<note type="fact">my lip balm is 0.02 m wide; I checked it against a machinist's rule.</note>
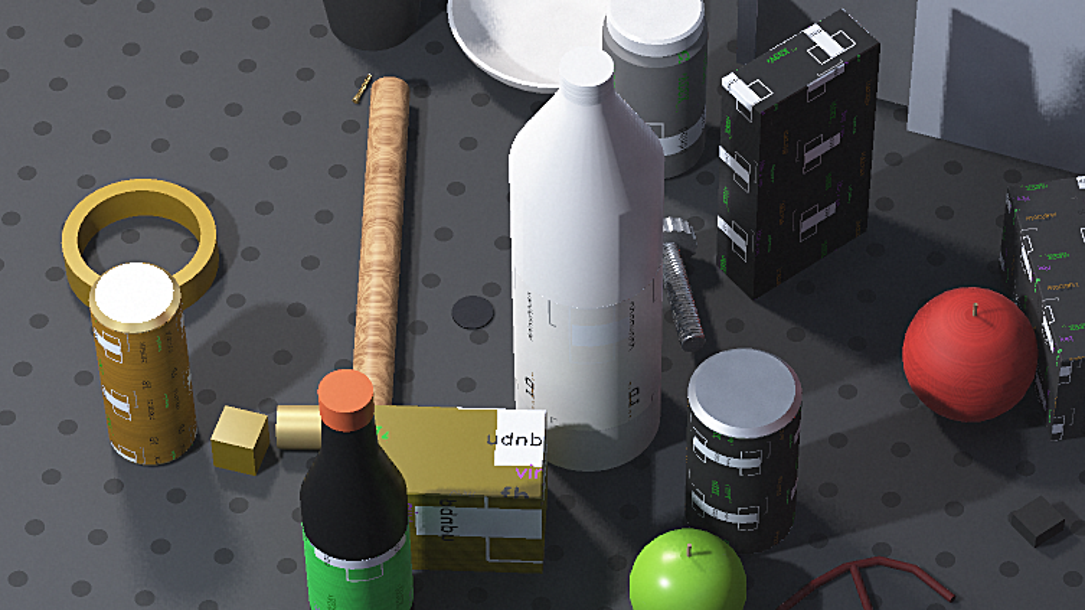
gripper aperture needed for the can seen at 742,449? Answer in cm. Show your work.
Distance from the camera: about 255.2 cm
Opposite edges: (686, 449), (797, 452)
Apparent size = sqrt((797 - 686)^2 + (452 - 449)^2) = 111 px
Focal length: about 4410 px
Physical size = distance from the camera * apparent size / focal length = 255.2 * 111 / 4410 = 6.4 cm
